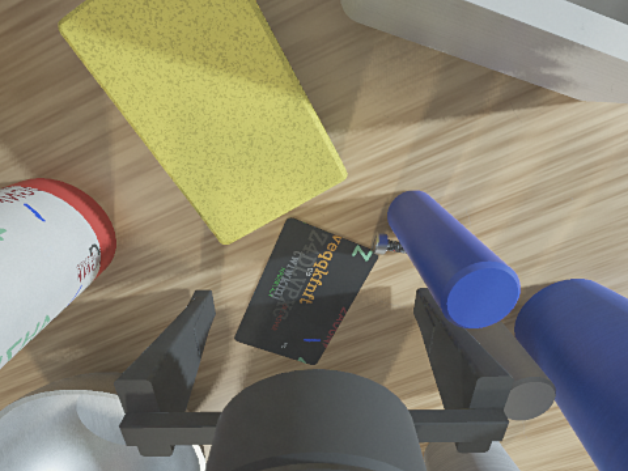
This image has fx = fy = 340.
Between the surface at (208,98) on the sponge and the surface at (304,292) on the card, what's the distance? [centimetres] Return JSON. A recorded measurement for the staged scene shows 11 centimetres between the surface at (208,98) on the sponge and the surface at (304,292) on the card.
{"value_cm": 11}
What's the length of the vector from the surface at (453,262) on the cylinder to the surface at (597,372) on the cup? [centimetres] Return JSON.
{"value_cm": 10}
